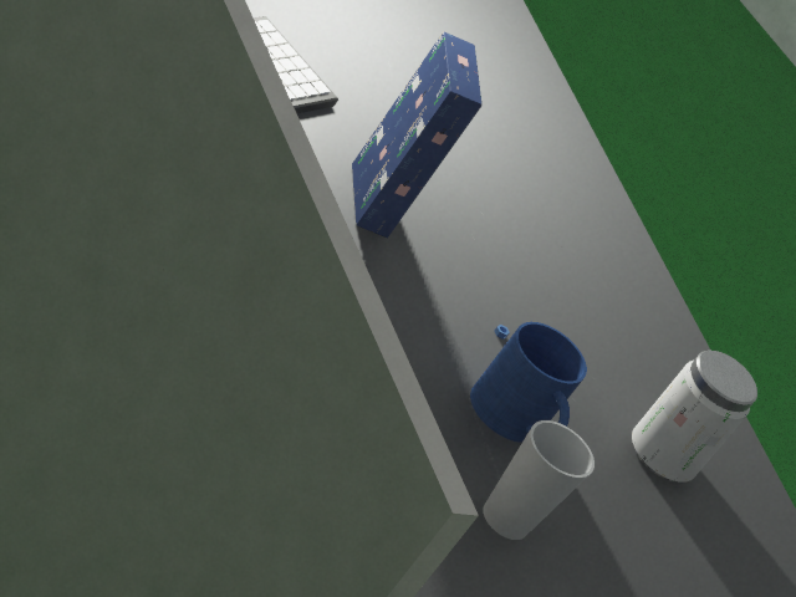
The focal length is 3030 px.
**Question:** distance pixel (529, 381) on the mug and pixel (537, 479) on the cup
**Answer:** 0.15 metres

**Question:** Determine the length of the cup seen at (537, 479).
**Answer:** 0.12 metres

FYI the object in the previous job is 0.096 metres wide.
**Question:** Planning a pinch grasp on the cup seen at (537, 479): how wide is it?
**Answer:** 0.06 metres

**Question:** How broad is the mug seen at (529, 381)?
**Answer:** 0.1 metres

